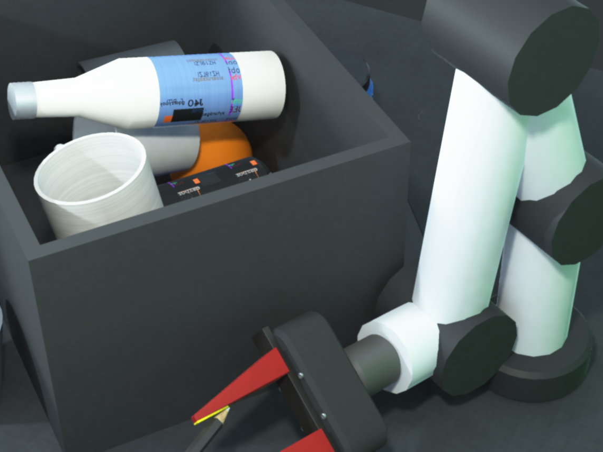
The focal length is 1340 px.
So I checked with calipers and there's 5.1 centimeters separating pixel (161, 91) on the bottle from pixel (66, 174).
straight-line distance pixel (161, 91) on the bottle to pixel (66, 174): 5.1 centimeters.
